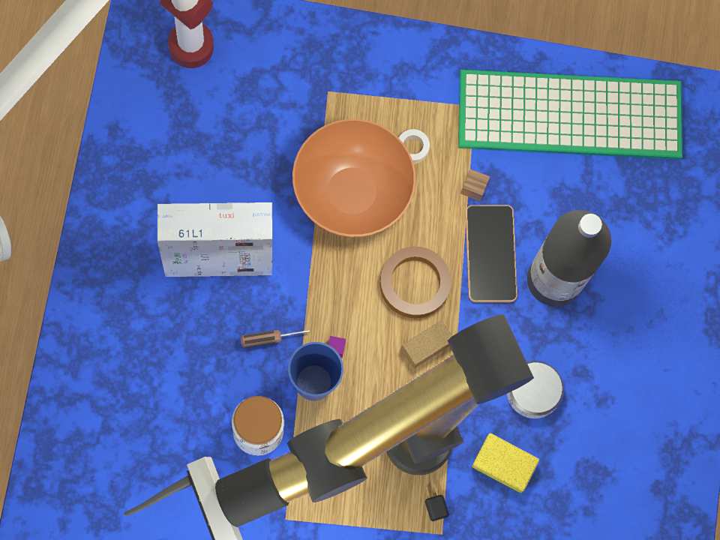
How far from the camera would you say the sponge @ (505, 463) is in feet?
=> 8.5 ft
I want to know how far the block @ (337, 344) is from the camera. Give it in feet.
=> 8.6 ft
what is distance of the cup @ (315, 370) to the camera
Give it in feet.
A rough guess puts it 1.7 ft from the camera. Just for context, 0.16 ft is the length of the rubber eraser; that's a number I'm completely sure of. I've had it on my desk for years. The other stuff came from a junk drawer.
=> 8.6 ft
